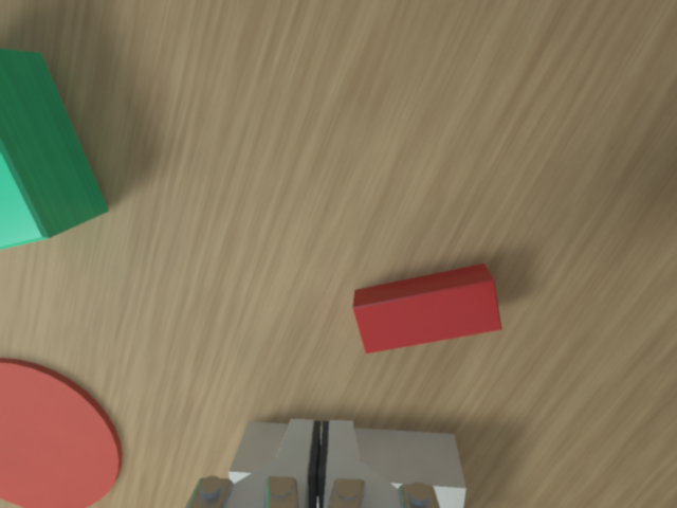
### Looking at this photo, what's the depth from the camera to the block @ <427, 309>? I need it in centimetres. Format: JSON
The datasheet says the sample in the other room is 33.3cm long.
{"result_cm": 17.3}

